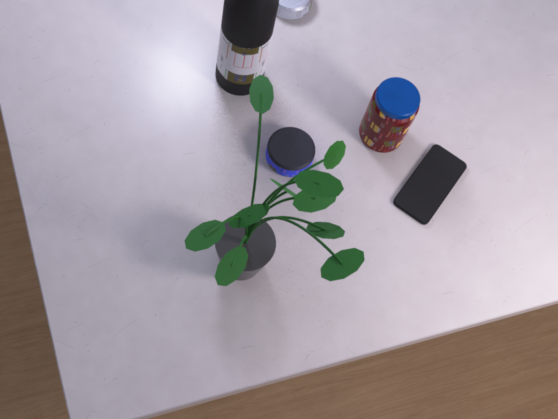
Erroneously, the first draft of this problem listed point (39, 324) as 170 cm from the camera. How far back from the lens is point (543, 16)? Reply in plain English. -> That's 185 cm.
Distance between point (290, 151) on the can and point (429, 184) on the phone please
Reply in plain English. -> Somewhere around 26 cm.
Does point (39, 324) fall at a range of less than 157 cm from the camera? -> no
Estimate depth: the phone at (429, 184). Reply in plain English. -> 166 cm.
